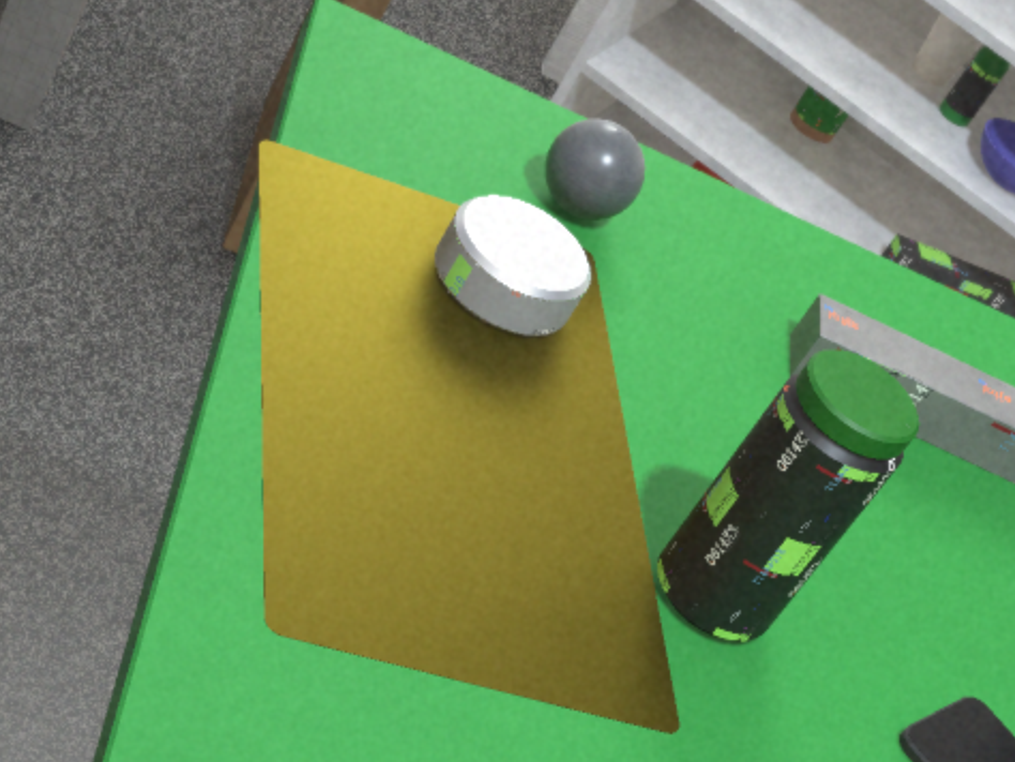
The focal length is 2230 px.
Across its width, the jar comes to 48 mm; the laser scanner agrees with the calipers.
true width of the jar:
48 mm.
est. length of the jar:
118 mm.
